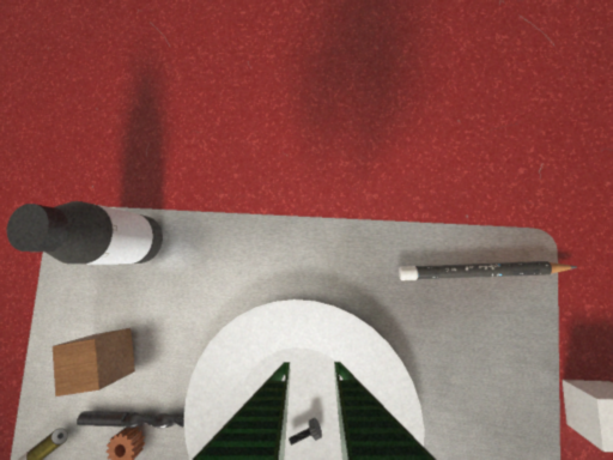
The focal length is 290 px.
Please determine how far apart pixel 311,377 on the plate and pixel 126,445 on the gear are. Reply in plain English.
They're about 0.167 meters apart.

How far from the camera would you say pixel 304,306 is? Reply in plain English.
Pixel 304,306 sits about 0.235 meters away.

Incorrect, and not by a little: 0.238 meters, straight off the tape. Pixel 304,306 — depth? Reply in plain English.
No need to estimate: it's 0.238 meters.

